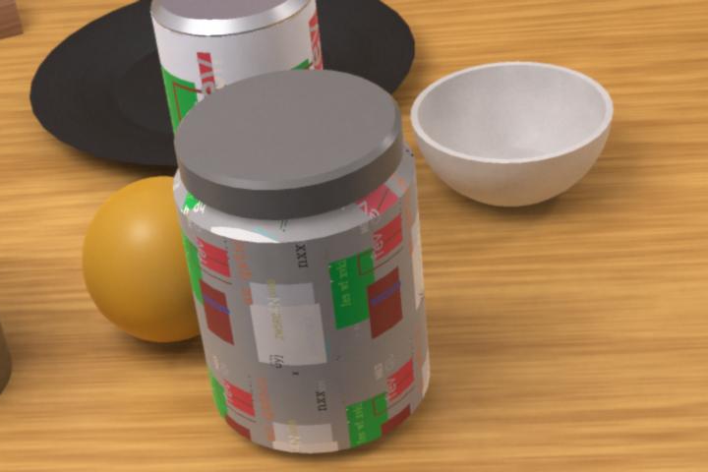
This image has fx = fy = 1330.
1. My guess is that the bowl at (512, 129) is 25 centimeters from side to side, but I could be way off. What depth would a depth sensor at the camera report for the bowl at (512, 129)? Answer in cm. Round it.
63
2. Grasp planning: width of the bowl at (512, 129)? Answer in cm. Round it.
8
